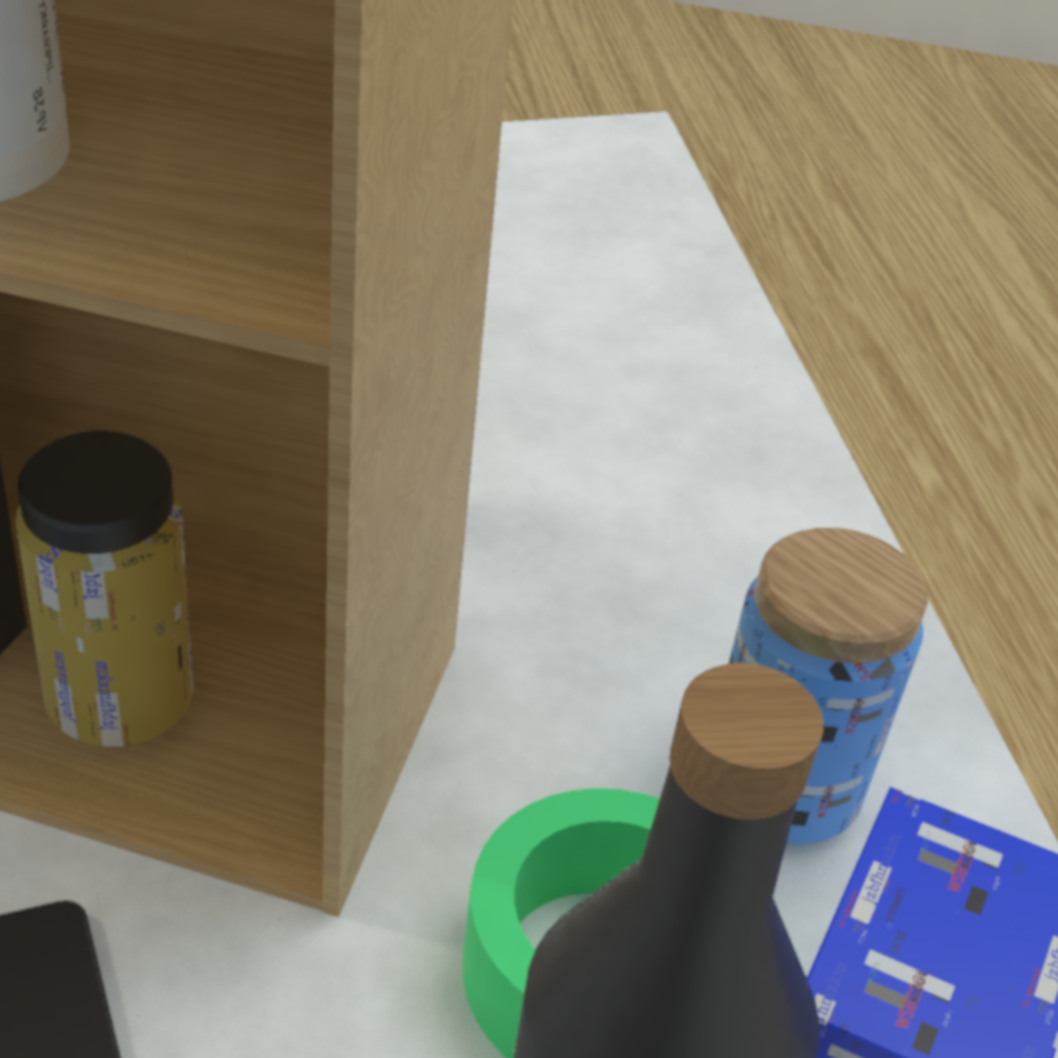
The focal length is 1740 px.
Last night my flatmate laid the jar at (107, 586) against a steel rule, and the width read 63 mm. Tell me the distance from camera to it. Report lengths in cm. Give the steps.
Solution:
Physical span: about 6.3 cm, as given
Edge pixels: (28, 600), (185, 575)
Apparent span = sqrt((185 - 28)^2 + (600 - 575)^2) = 159 px
Distance = focal length * physical span / apparent span = 1740 * 6.3 / 159 = 68.9 cm
